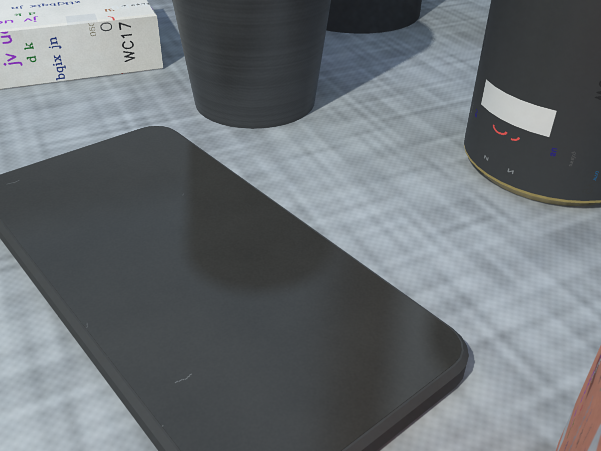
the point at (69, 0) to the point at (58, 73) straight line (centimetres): 4.2
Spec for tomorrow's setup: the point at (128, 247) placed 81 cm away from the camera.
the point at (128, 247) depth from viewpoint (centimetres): 18.5
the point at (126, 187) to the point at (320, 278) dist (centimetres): 7.7
